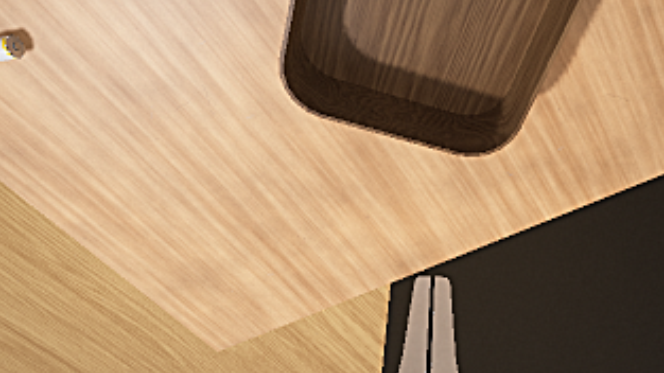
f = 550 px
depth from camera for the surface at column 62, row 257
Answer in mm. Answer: 1755
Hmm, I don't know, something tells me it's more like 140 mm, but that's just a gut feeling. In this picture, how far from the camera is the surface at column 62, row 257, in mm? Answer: 1755
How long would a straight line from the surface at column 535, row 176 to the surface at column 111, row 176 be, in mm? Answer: 314
